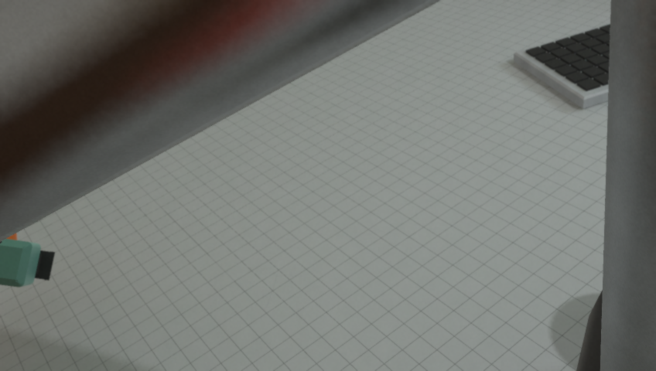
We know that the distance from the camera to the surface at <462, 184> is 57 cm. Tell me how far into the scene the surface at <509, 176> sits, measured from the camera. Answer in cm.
About 56.7 cm
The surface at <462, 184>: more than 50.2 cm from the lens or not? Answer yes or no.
Yes
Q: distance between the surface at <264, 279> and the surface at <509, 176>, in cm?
About 23.4 cm
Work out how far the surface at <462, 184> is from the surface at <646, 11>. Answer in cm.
About 43.7 cm
